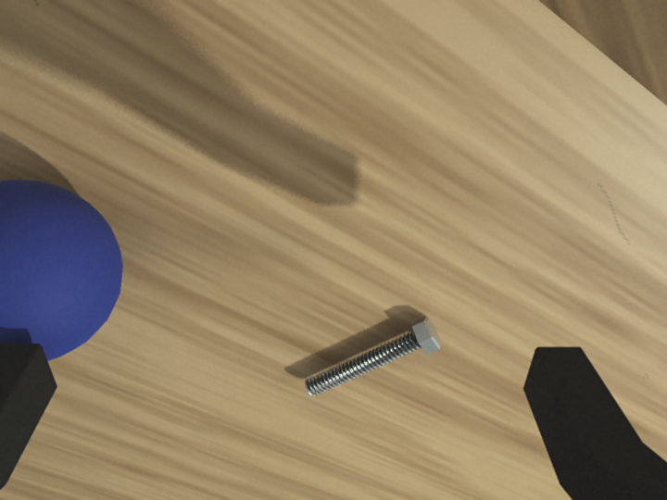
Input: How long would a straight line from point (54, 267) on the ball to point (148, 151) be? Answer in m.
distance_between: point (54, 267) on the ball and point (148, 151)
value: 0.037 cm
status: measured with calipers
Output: I think there's been a mix-up: it looks like 0.037 m, not 0.037 cm.
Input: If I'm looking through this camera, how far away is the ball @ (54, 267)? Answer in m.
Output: ~0.114 m.
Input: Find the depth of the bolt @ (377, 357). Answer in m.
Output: ~0.167 m.
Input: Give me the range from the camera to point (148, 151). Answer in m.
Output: ~0.136 m.
